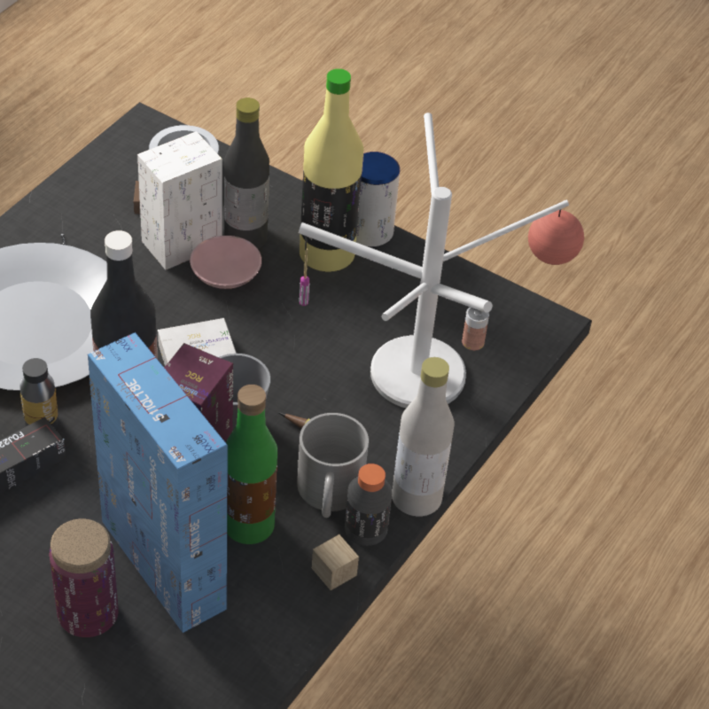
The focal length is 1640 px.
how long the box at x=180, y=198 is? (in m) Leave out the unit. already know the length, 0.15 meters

0.15

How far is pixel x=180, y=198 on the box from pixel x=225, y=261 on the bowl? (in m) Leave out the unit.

0.11

